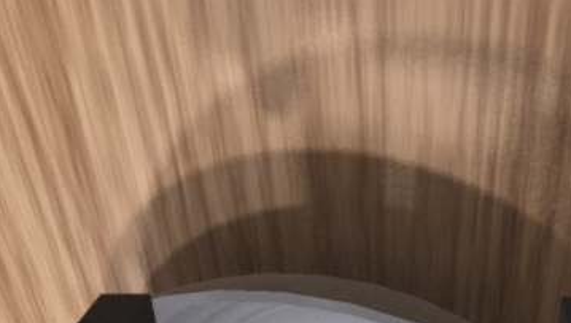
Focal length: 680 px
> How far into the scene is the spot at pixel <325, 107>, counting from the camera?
0.158 m.
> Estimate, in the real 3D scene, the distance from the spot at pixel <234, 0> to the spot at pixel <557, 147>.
0.077 m.
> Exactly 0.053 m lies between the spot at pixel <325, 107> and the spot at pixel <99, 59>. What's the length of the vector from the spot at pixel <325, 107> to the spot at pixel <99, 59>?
0.053 m.
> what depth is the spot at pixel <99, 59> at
0.168 m.
